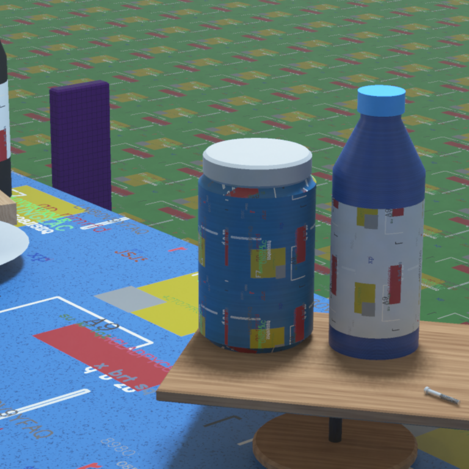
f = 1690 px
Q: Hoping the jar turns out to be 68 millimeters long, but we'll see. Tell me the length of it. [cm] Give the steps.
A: Distance ≈ 110.1 cm
Edge pixels: (257, 138), (257, 353)
Size in pixels = 353 − 138 = 215 px
Physical size = distance × size in pixels ÷ focal length = 110.1 × 215 ÷ 1690 = 14.0 cm
